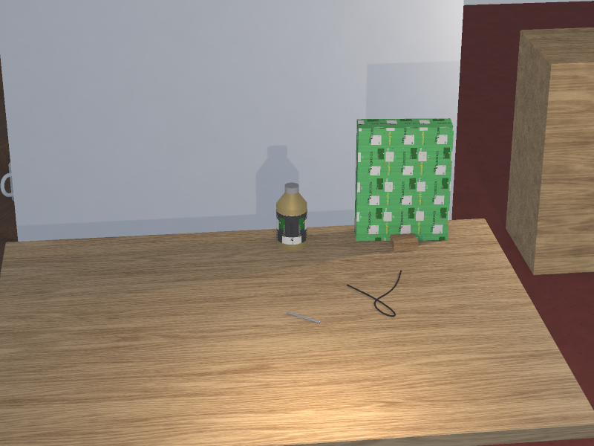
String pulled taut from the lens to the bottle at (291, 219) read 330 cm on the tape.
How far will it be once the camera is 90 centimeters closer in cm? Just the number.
240
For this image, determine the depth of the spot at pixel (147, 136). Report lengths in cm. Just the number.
373
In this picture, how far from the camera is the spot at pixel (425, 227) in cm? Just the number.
337
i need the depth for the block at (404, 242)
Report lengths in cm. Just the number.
333
